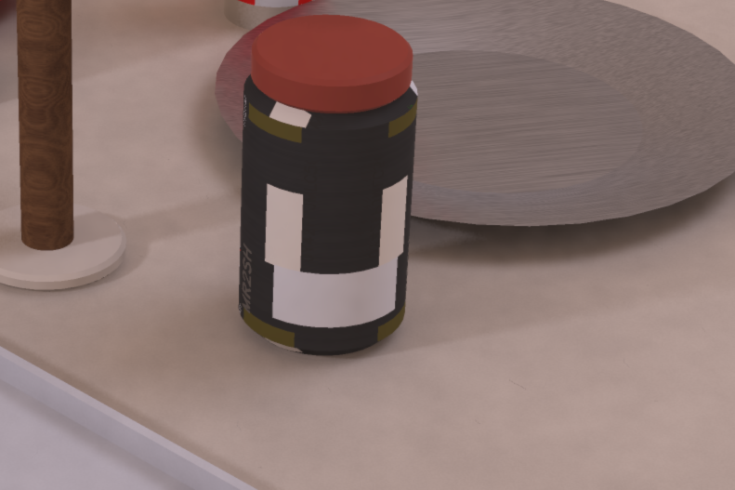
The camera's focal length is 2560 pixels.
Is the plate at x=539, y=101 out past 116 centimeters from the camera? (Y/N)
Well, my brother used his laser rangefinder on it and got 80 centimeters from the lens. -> N.
